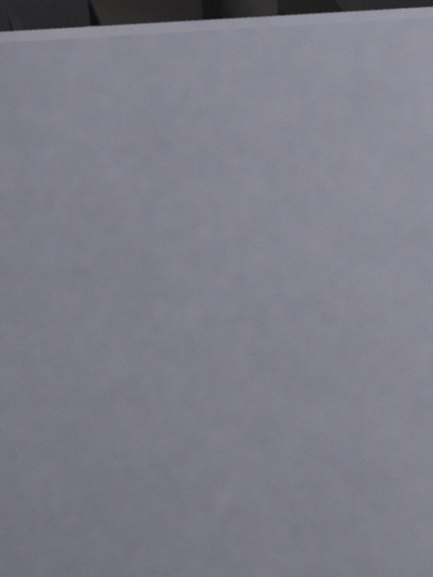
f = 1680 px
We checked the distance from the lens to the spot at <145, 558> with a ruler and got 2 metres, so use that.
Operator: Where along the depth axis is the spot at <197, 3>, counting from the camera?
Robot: 2.4 metres.
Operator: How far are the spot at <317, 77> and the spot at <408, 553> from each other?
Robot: 0.64 metres.
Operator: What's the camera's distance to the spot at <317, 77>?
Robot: 1.65 metres.
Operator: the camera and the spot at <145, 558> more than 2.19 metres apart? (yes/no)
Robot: No.
